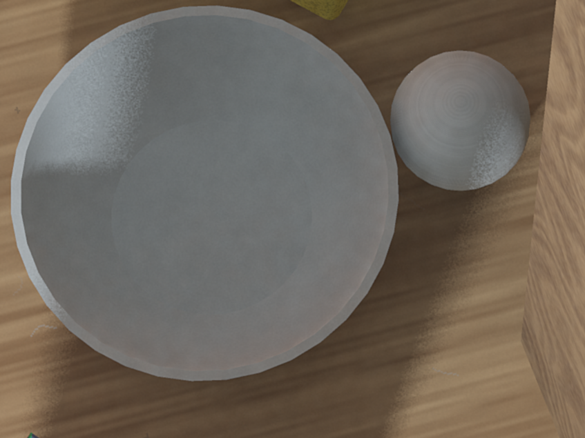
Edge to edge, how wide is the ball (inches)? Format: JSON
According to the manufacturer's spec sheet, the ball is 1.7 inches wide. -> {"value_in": 1.7}
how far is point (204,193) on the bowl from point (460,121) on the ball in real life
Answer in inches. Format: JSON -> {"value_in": 3.6}
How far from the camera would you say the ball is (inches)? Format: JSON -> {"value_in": 41.6}
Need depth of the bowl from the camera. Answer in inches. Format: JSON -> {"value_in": 43}
